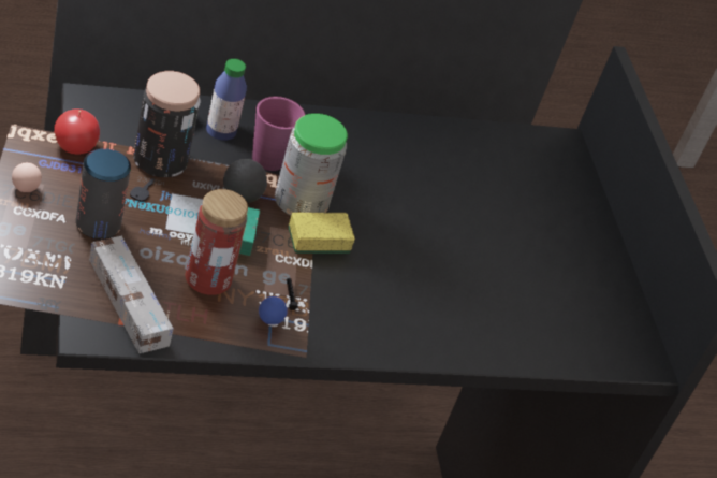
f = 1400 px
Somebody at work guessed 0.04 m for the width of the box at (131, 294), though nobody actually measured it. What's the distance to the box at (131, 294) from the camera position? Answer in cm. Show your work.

True span ≈ 5.3 cm
Edge pixels: (113, 303), (148, 284)
Span in the image = √((148 - 113)² + (303 - 284)²) = 40 px
Depth = focal length × true span / span in the image = 1400 × 5.3 / 40 = 185.5 cm
